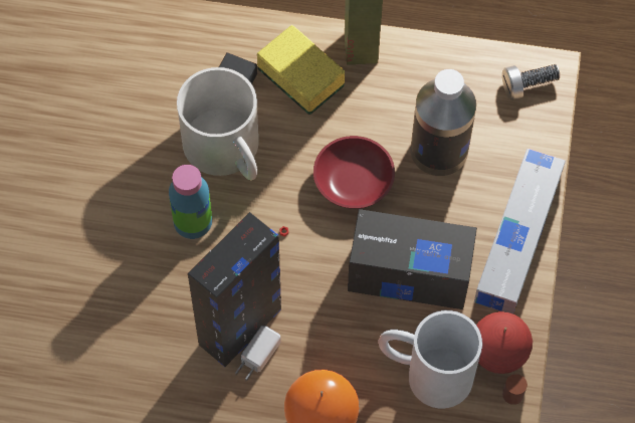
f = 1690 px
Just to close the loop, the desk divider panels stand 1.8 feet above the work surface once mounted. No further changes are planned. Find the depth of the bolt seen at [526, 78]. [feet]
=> Looks like 6.3 feet.
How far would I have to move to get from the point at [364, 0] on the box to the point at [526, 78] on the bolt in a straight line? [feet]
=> 0.7 feet or so.
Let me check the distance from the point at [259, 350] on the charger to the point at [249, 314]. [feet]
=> Straight line: 0.2 feet.
